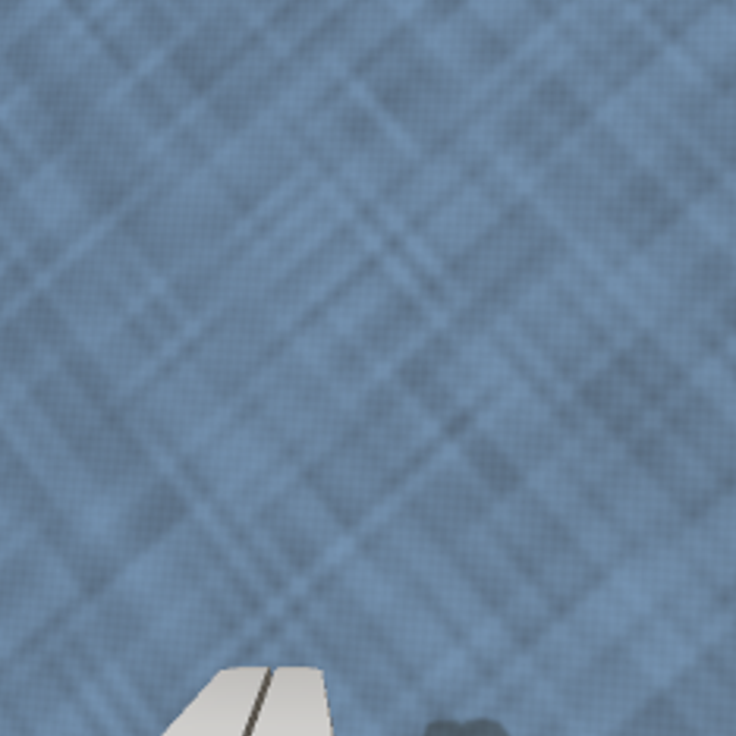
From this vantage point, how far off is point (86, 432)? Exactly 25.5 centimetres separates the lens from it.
Depth: 25.5 centimetres.
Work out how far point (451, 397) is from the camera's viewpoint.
Depth: 22.9 centimetres.
